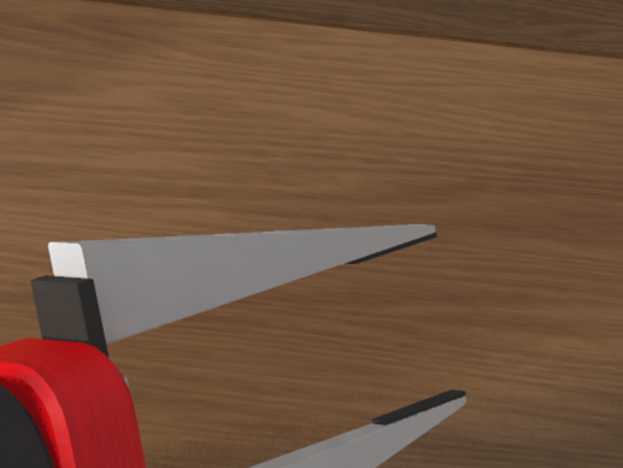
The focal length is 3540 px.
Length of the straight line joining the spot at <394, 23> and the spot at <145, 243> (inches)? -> 46
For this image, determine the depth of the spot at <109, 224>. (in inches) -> 55
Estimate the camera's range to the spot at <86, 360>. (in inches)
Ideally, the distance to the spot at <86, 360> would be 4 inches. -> 36
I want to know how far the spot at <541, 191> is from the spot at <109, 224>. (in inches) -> 7
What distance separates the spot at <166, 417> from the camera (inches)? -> 54
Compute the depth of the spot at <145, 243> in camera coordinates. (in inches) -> 37
